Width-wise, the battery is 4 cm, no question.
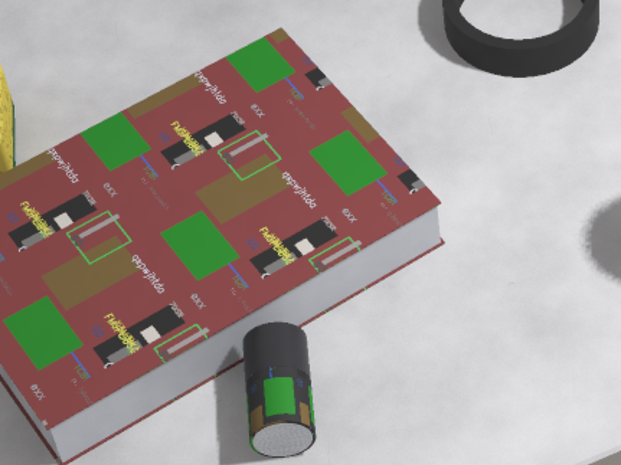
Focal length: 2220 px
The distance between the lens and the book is 148 cm.
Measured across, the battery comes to 4 cm.
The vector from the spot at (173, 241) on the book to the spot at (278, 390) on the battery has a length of 14 cm.
